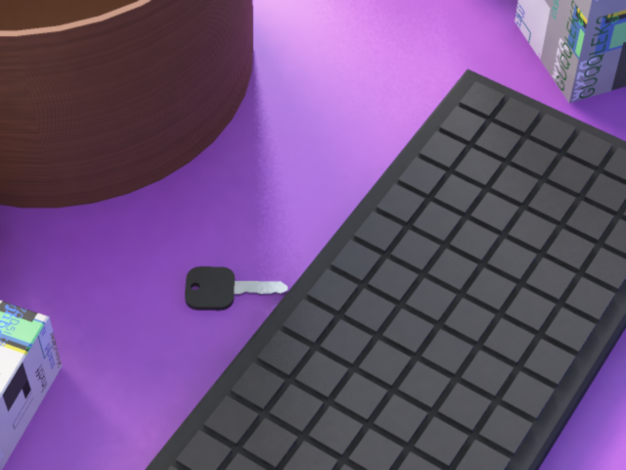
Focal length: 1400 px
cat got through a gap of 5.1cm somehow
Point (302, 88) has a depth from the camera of 69.8cm.
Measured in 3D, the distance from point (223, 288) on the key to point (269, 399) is 7cm.
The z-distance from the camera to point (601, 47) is 66.7cm.
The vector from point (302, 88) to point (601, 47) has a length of 14.6cm.
